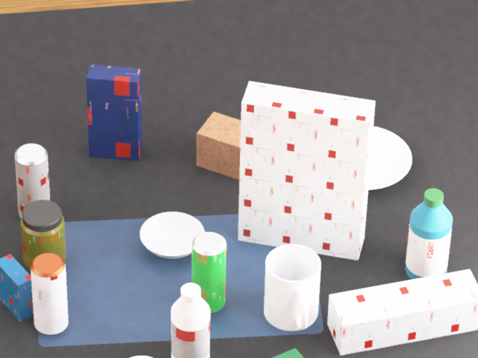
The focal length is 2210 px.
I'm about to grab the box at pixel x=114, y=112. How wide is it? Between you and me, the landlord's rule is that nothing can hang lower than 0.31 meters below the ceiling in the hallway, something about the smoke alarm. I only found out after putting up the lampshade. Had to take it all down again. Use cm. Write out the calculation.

Depth ≈ 367.5 cm
Opposite edges: (87, 113), (140, 112)
Span in the image = √((140 - 87)² + (113 - 112)²) = 53 px
Actual span = depth × span in the image / focal length = 367.5 × 53 / 2210 = 8.8 cm
